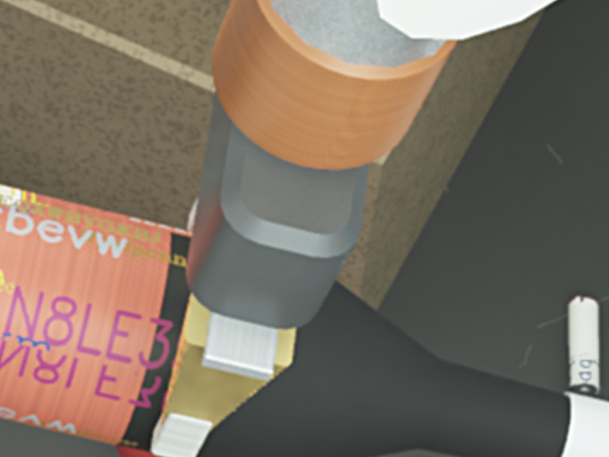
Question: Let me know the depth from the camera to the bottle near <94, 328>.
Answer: Roughly 0.877 metres

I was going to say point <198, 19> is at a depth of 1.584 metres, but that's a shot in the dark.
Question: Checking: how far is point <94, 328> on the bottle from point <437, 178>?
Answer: Roughly 0.508 metres

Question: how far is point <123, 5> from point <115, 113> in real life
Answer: Roughly 0.197 metres

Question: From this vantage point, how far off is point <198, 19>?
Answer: Roughly 1.446 metres

